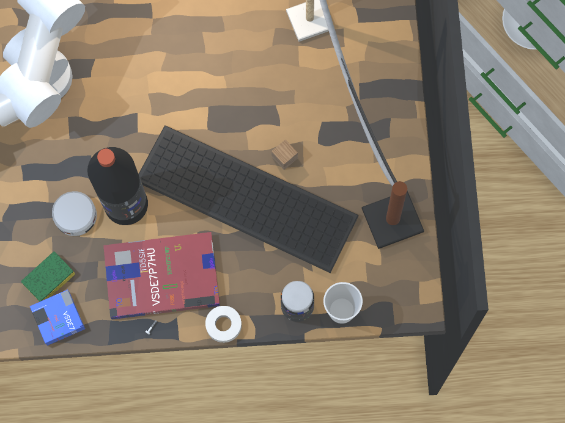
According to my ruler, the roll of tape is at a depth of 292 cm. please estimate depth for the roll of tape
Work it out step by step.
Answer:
Depth ≈ 292.0 cm (given)
No estimate is needed, so the answer is 292.0 cm.
